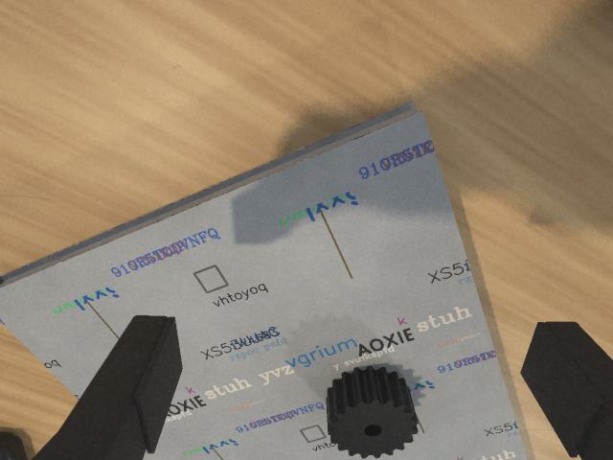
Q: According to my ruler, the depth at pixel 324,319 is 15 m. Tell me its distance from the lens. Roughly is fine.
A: 15 m can't be right. It looks like about 15 centimetres.
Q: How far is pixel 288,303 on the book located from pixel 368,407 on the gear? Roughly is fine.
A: Around 5 centimetres.
